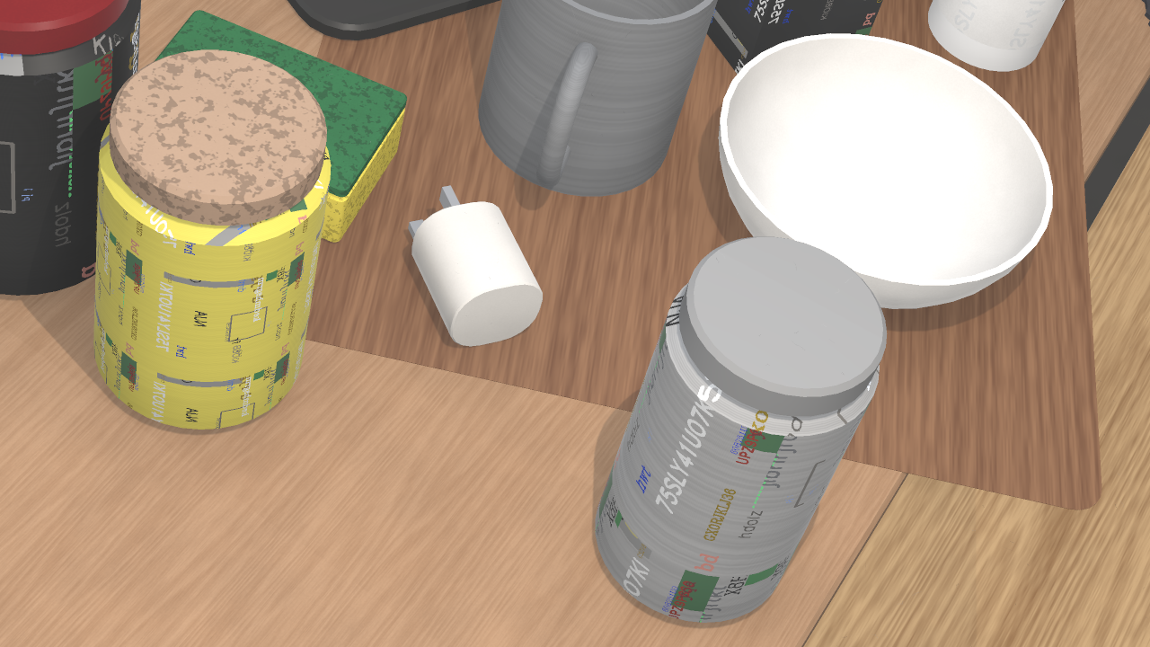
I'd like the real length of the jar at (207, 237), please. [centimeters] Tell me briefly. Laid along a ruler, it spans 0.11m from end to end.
11 cm end to end.

